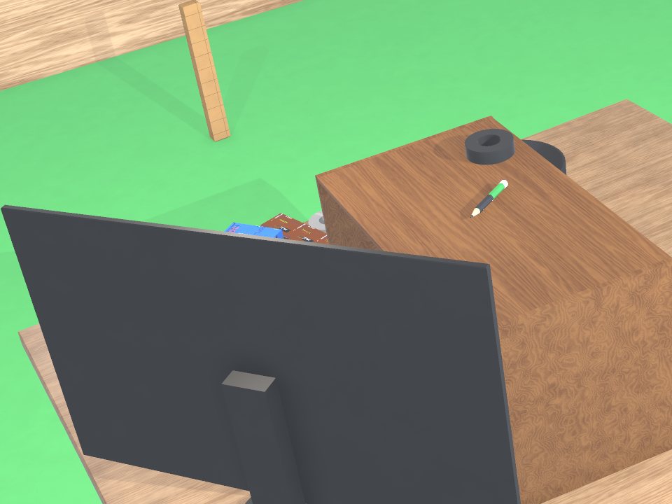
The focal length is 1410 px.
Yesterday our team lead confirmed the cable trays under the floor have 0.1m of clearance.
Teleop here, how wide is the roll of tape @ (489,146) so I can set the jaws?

around 0.06m

